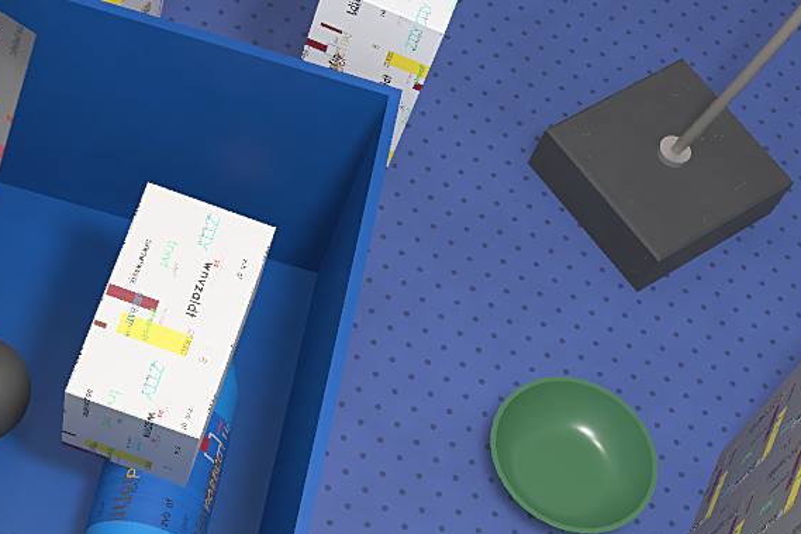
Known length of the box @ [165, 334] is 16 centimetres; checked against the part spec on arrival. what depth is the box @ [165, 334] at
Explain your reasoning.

Real size ≈ 16.0 cm (from the question)
Edge pixels: (117, 462), (210, 205)
Apparent size = √((210 - 117)² + (462 - 205)²) = 273 px
Focal length ≈ 1830 px
Distance from the camera = focal length × real size / apparent size = 1830 × 16.0 / 273 = 107.3 cm
